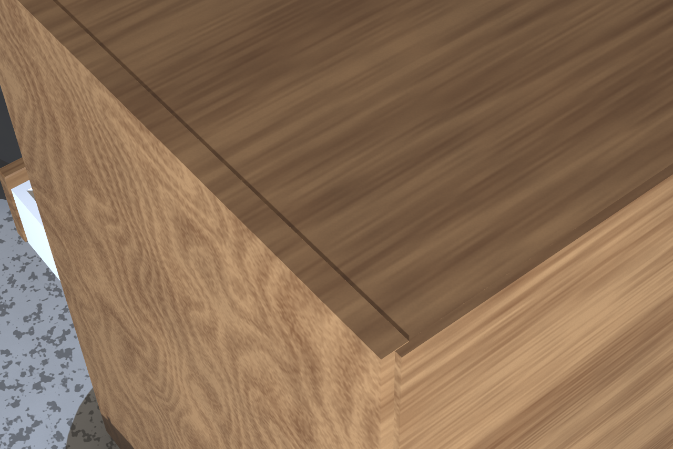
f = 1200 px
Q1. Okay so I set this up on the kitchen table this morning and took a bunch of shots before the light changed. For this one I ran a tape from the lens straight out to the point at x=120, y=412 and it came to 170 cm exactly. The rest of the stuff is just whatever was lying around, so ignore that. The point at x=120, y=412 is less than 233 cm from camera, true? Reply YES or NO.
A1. YES

